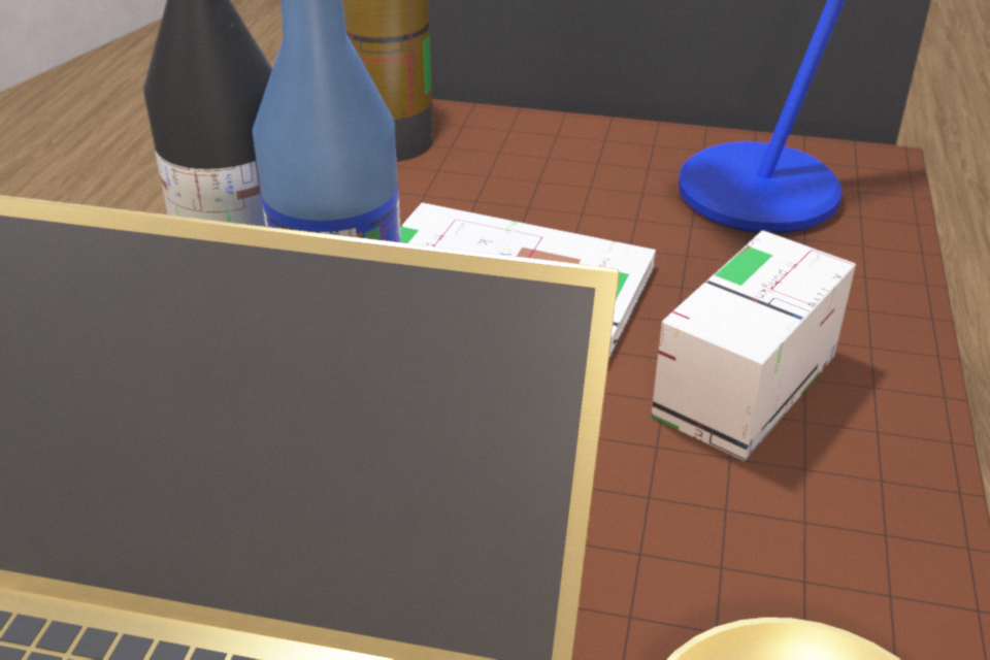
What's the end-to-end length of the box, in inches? 5.8 inches
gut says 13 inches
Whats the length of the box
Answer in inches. 5.8 inches
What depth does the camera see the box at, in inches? 24.8 inches
